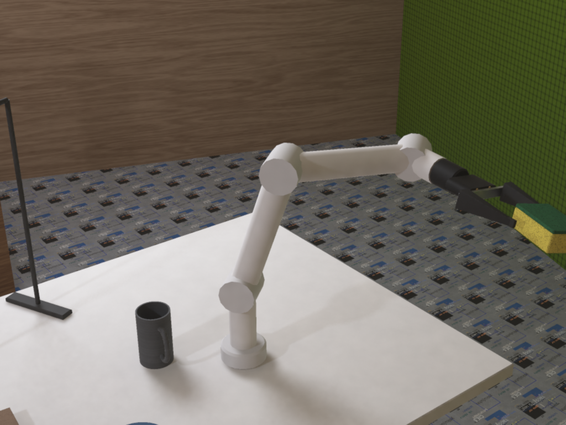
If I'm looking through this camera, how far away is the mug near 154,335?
1.57 m
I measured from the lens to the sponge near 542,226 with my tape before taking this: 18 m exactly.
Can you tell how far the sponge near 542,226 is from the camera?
I think there's been a mix-up: it looks like 1.31 m, not 18 m.
